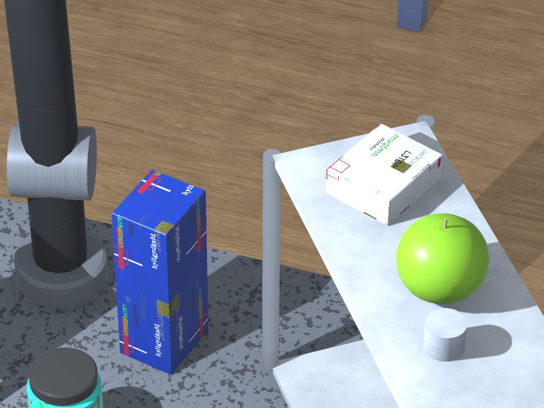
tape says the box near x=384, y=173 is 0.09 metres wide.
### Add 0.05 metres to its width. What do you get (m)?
0.14

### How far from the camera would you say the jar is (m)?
2.15

